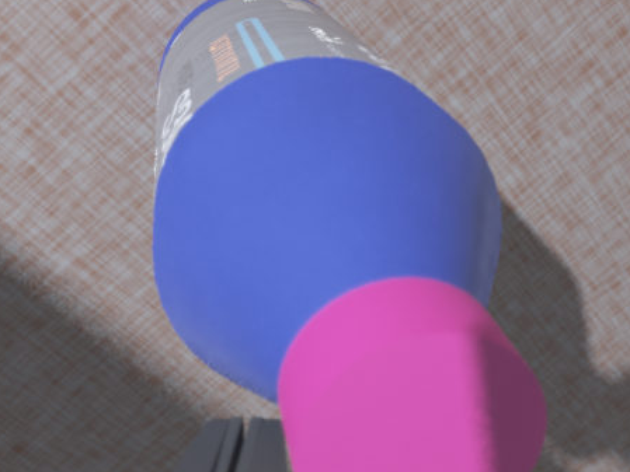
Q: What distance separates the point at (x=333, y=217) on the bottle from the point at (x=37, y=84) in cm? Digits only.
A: 15.6
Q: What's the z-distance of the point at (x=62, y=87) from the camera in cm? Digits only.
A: 23.3
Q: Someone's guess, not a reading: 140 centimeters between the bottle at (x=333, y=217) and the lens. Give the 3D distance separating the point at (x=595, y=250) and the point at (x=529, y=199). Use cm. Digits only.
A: 3.7
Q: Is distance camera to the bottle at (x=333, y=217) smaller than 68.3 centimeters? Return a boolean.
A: true
